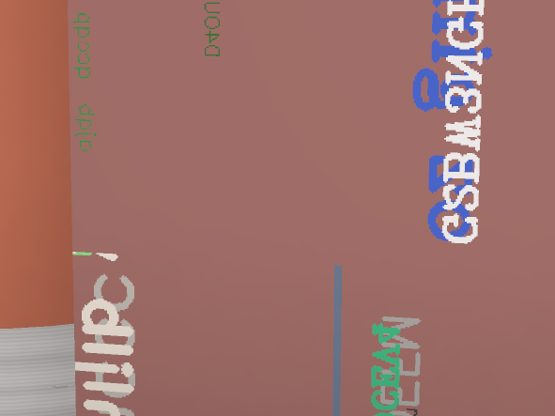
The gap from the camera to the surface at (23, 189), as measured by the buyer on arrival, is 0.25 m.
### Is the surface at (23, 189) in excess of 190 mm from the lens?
Yes

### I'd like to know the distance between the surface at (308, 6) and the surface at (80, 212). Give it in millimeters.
Approximately 41 mm

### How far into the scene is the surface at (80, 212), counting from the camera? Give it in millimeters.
Approximately 210 mm

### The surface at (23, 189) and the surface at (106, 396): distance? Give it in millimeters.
Approximately 49 mm

